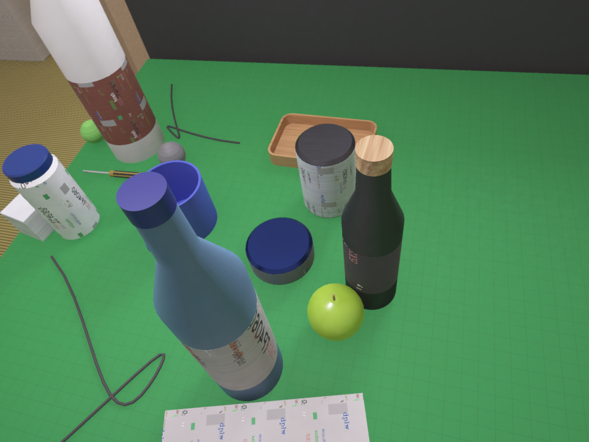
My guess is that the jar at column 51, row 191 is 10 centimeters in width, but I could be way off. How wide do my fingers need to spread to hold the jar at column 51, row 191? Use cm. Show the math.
Distance ≈ 57.2 cm
Edge pixels: (34, 208), (69, 174)
Span in the image = sqrt((69 - 34)^2 + (208 - 174)^2) = 49 px
Focal length ≈ 440 px
Actual span = distance * span in the image / focal length = 57.2 * 49 / 440 = 6.4 cm
